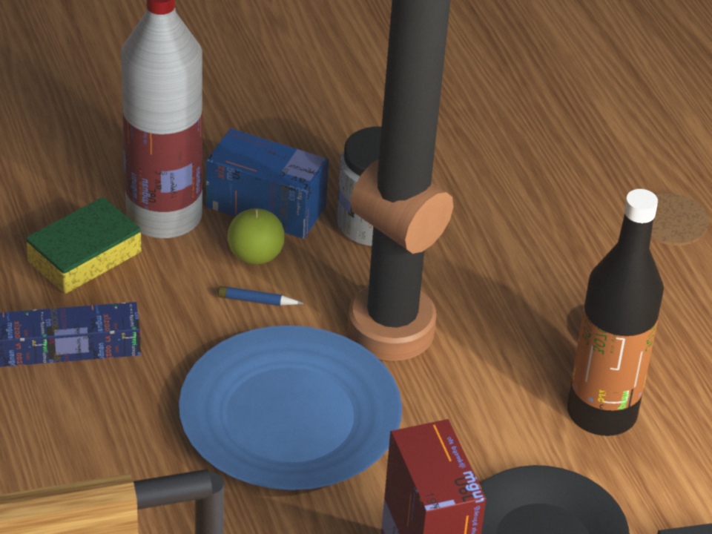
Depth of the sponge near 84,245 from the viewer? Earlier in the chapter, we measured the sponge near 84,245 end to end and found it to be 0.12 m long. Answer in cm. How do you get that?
Physical size = 12.0 cm (from the question)
Edges: (38, 269), (129, 219)
Apparent size = √((129 − 38)² + (269 − 219)²) = 104 px
Focal length ≈ 2160 px
Distance = focal length × physical size / apparent size = 2160 × 12.0 / 104 = 249.2 cm
